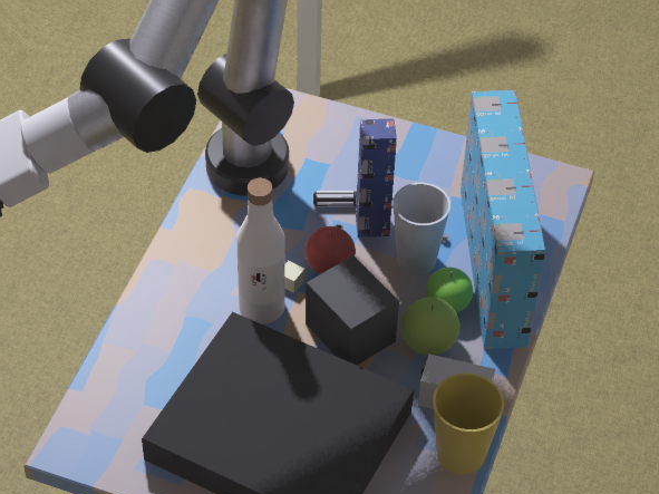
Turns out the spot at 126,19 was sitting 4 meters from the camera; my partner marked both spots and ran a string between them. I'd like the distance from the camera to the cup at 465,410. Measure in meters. 2.09 meters
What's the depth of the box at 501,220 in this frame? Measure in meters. 2.09 meters
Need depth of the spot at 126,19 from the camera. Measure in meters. 4 meters
